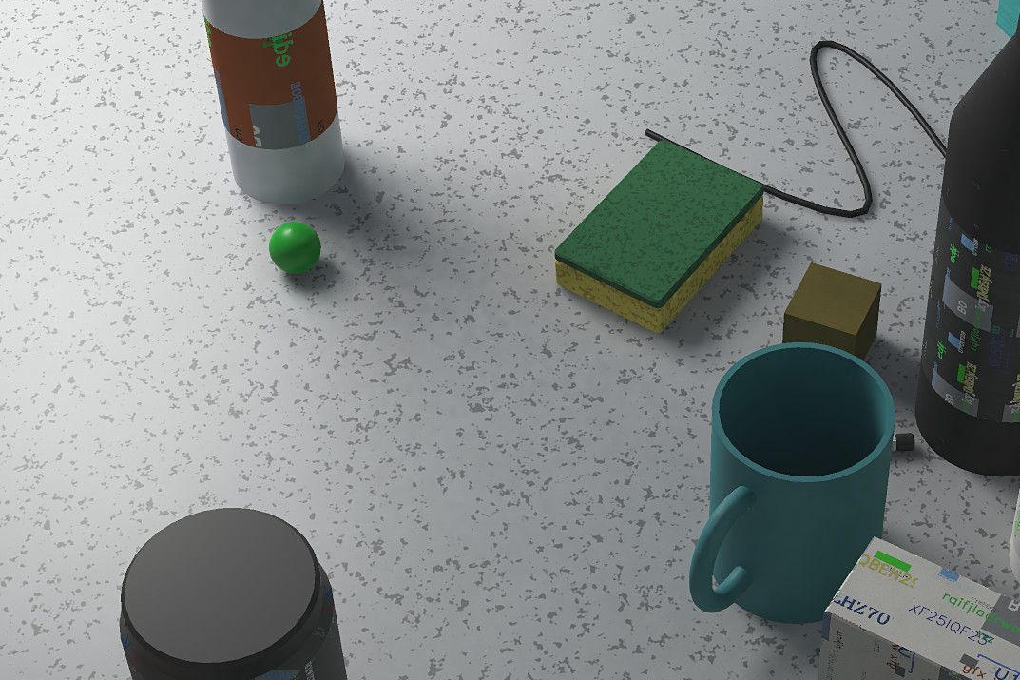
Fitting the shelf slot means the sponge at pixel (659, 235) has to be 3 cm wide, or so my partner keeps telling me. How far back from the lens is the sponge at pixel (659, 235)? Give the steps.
True span ≈ 7.0 cm
Endpoints: (611, 191), (709, 278)
Span in pixels = √((709 − 611)² + (278 − 191)²) = 131 px
Focal length ≈ 2370 px
Distance from the camera = focal length × true span ÷ span in pixels = 2370 × 7.0 ÷ 131 = 126.6 cm
